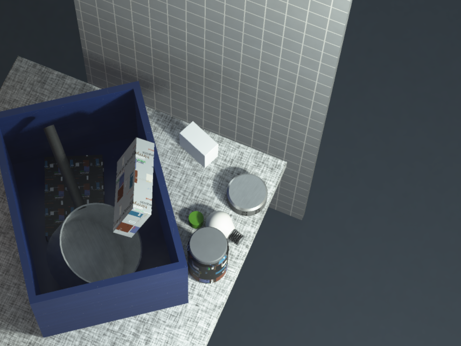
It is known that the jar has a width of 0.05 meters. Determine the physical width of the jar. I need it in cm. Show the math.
Real size ~ 5.0 cm (as stated)
There's nothing to calculate: the width is 5.0 cm.
